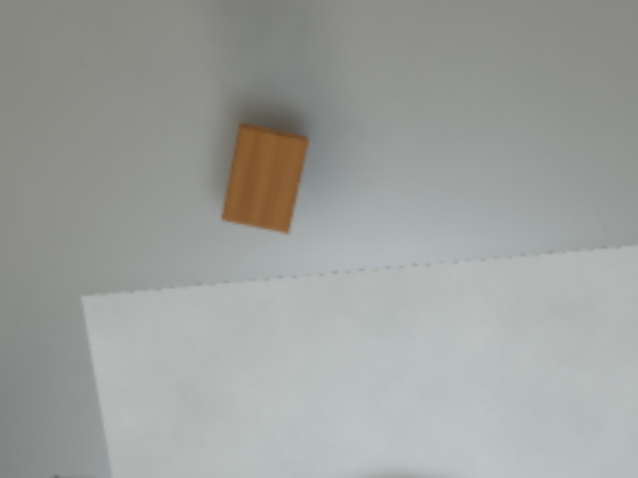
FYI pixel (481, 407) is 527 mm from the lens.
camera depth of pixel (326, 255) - 499 mm
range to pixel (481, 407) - 527 mm
